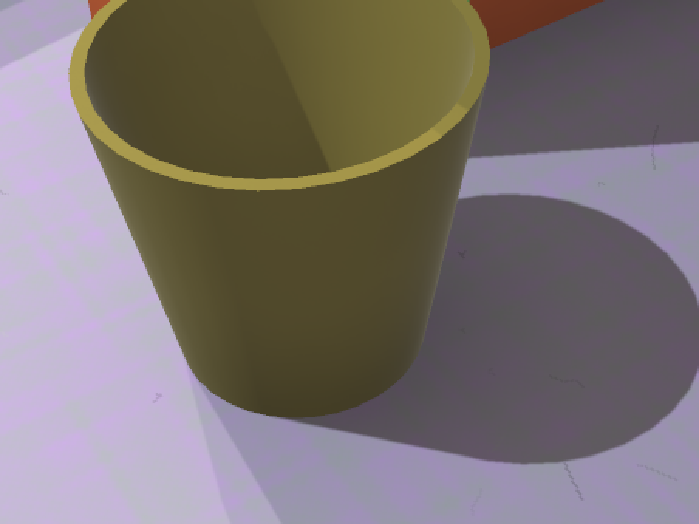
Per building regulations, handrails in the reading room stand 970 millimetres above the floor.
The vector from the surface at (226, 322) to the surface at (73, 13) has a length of 178 millimetres.
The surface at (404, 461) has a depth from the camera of 289 millimetres.
